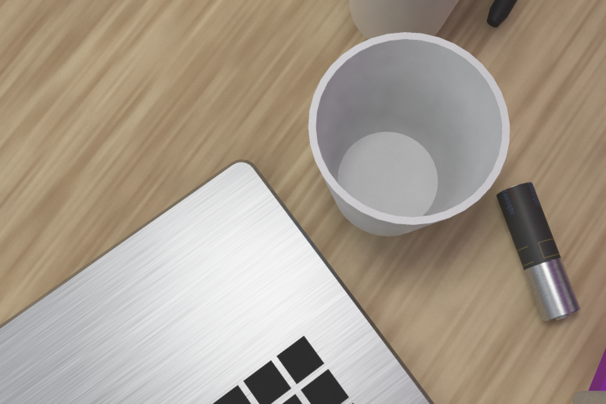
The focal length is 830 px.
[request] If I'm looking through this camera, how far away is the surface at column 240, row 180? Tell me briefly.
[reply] Estimated at 0.4 metres.
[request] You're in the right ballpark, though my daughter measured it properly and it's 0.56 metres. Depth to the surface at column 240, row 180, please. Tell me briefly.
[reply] Using the given value, 0.56 metres.
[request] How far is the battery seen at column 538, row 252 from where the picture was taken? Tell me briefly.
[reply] 0.54 metres from the camera.
